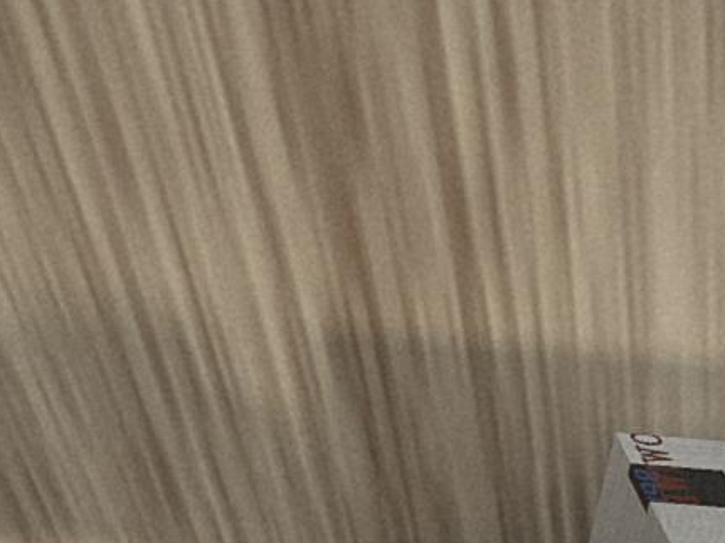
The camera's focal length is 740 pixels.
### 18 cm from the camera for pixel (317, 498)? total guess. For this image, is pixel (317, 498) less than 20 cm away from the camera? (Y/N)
Y

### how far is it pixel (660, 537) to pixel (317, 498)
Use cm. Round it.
6 cm

